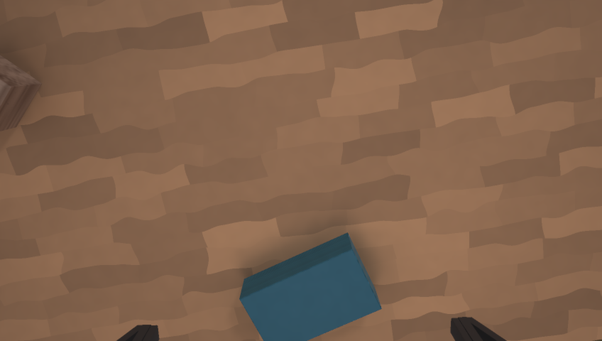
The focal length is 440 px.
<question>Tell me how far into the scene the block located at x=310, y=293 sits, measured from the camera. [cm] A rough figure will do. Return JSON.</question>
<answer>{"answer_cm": 25}</answer>
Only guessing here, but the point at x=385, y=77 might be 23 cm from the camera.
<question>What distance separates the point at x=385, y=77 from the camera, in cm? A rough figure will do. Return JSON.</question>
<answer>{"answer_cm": 24}</answer>
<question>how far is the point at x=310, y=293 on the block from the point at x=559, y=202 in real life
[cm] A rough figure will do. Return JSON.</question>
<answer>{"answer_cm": 16}</answer>
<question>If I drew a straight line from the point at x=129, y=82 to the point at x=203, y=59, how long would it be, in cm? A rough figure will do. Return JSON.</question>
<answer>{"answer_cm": 4}</answer>
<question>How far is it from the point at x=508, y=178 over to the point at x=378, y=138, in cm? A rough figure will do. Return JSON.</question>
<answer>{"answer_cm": 8}</answer>
